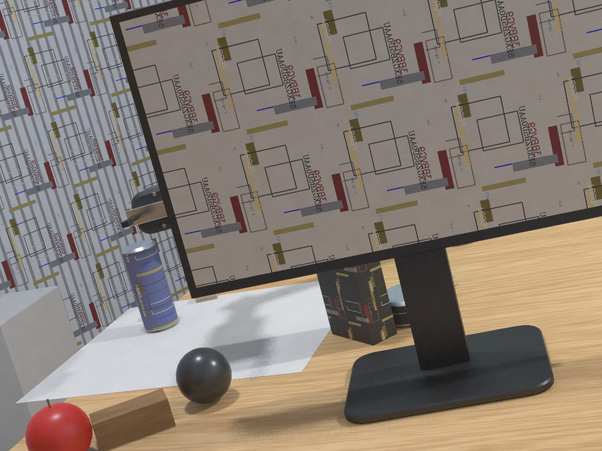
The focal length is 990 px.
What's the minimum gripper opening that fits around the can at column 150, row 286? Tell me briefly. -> Maybe 5.2 cm.
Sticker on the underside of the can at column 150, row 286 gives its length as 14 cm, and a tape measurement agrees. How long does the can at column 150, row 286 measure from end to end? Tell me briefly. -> 14 cm.
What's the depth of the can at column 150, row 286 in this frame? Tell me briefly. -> The depth is 148 cm.
